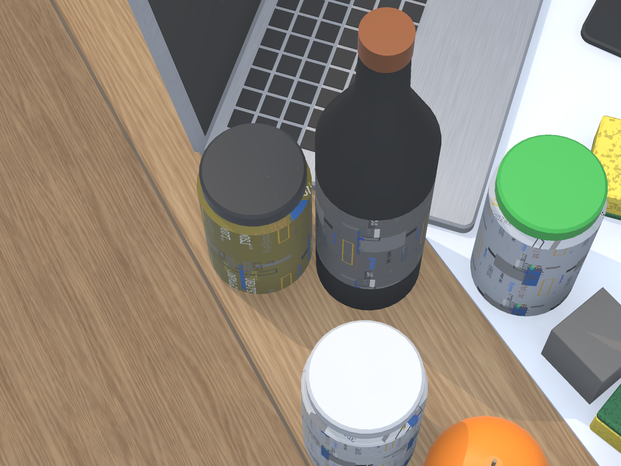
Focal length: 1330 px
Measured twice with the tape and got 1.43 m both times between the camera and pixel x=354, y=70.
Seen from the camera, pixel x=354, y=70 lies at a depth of 1.43 m.
